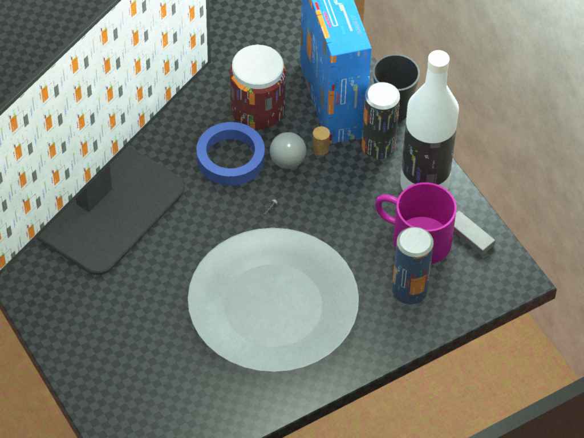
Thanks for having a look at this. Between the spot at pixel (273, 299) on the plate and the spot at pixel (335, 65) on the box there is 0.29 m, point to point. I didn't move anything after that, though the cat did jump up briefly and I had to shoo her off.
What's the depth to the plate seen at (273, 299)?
The camera is 2.41 m from the plate seen at (273, 299).
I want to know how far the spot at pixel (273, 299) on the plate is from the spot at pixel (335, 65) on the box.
You said it's 0.29 m.
